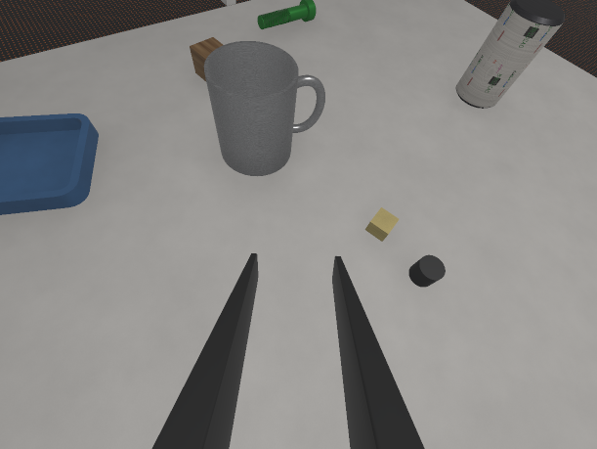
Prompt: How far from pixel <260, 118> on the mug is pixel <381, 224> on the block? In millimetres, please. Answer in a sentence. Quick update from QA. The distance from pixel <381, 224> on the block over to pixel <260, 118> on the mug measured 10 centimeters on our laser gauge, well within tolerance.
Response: A string stretched from pixel <381, 224> on the block to pixel <260, 118> on the mug would measure 100 mm.

